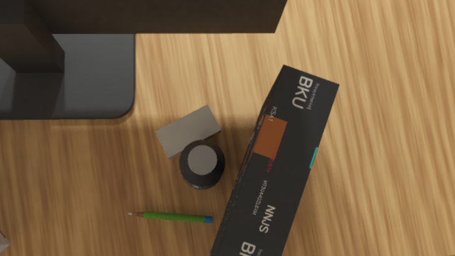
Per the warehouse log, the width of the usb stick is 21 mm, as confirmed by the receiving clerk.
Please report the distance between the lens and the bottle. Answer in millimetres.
990
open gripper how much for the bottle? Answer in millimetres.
49
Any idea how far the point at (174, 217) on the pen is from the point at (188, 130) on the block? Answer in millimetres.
102
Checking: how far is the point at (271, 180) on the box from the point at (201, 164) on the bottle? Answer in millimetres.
163
